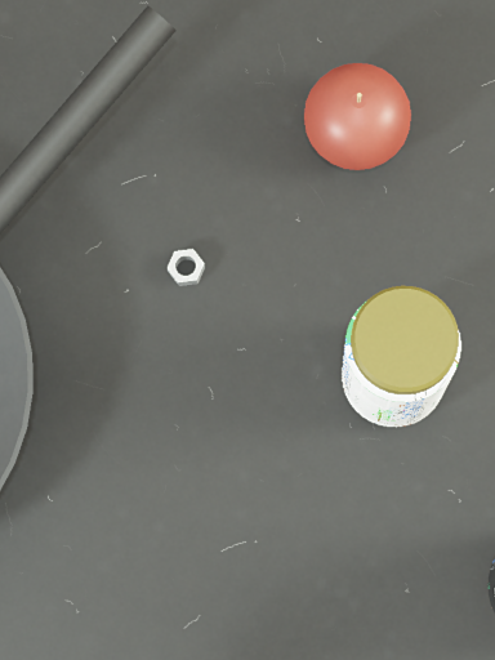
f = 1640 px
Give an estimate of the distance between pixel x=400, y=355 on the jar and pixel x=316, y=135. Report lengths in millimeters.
173 mm.

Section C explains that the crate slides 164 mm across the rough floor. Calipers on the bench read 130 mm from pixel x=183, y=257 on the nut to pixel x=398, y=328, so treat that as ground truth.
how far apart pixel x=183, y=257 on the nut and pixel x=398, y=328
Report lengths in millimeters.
130 mm.

